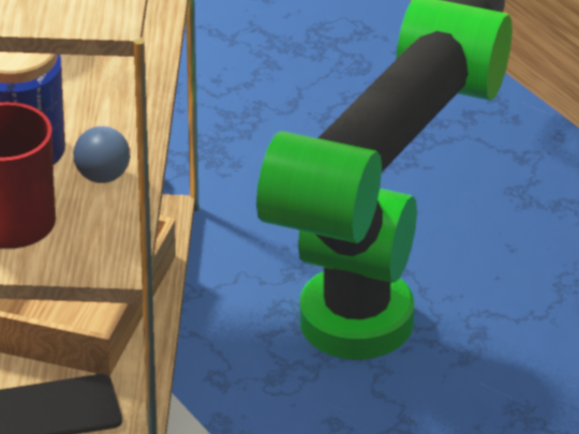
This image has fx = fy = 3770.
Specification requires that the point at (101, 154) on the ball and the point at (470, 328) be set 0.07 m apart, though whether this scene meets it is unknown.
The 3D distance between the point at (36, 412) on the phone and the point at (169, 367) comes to 0.15 m.
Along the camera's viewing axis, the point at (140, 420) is 3.59 m out.
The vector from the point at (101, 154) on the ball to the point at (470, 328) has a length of 0.5 m.
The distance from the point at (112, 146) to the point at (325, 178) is 0.2 m.
